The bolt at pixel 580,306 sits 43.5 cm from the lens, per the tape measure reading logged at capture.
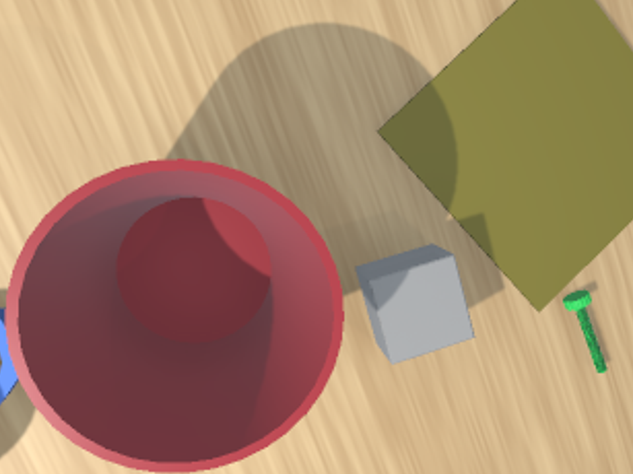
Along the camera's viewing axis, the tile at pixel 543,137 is 43.3 cm out.
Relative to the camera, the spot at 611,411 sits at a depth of 46.2 cm.
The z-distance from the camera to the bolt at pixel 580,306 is 43.5 cm.
